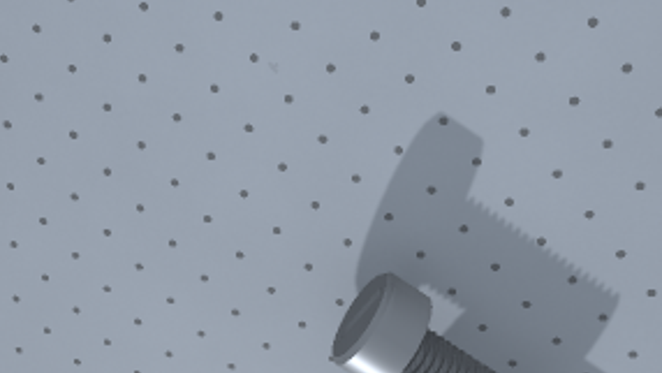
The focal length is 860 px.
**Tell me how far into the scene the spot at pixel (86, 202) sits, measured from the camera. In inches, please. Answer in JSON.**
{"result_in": 6.5}

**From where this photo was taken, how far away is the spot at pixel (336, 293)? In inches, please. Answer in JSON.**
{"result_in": 6.6}

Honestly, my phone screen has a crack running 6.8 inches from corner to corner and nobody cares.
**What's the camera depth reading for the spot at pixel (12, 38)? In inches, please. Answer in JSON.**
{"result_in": 6}

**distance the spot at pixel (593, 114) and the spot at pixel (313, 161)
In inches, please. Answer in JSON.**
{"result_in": 1.9}

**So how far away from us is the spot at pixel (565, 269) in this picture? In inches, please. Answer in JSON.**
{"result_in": 6.3}

